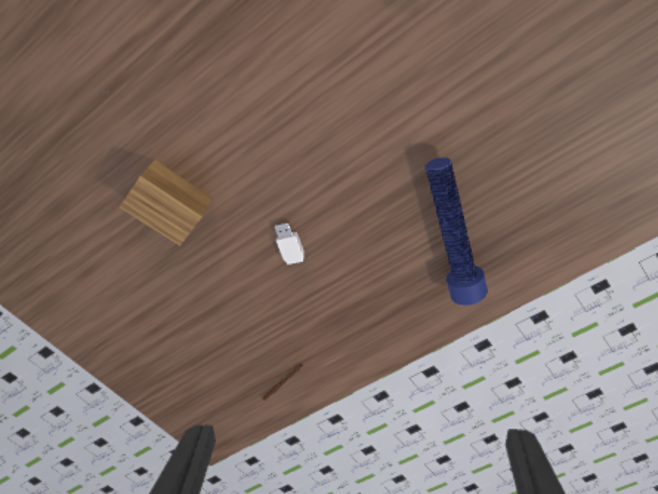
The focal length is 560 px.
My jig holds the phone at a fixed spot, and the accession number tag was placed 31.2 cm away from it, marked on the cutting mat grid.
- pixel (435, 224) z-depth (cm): 44.2
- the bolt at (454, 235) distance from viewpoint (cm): 41.9
